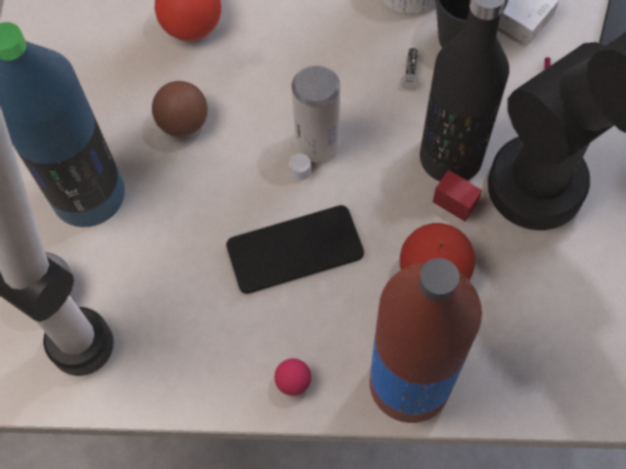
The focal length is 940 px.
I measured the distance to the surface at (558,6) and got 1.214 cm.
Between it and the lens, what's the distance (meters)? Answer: 1.214 cm can't be right. It looks like about 1.214 meters.
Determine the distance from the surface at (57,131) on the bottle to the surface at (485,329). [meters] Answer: about 0.499 meters
